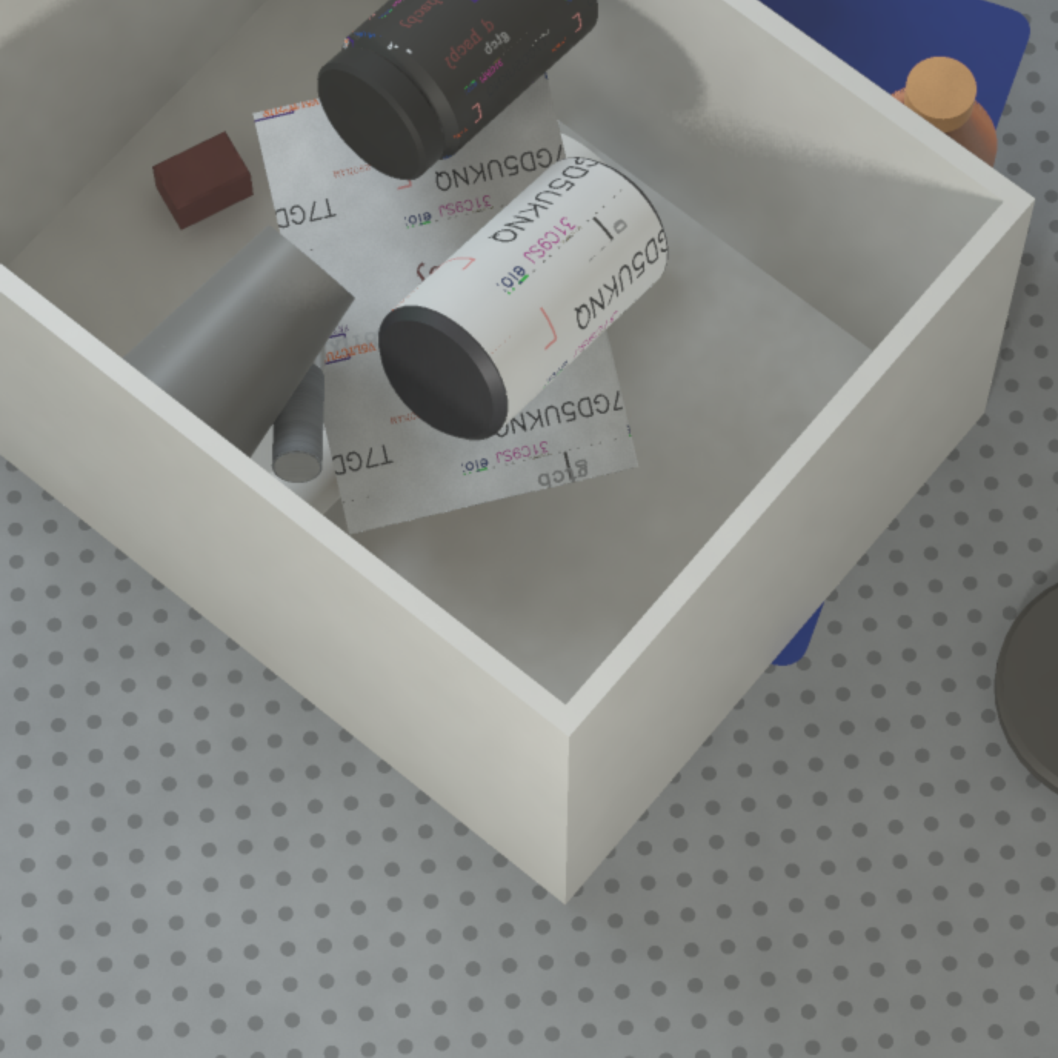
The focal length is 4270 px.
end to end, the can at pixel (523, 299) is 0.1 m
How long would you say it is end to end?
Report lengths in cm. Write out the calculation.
Real span = 10.0 cm (from the question)
No estimate is needed, so the answer is 10.0 cm.
